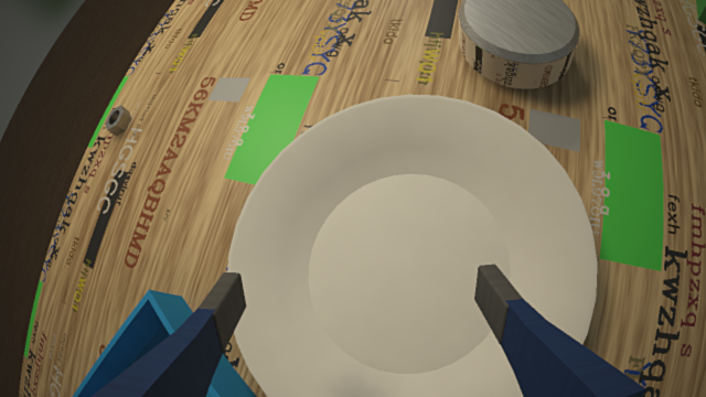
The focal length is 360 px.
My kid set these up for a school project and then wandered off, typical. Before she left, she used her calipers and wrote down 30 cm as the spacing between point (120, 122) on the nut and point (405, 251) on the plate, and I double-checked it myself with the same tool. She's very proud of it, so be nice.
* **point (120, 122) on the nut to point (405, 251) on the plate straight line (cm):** 30
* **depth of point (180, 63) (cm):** 32.1
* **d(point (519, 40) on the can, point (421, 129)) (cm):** 8.6
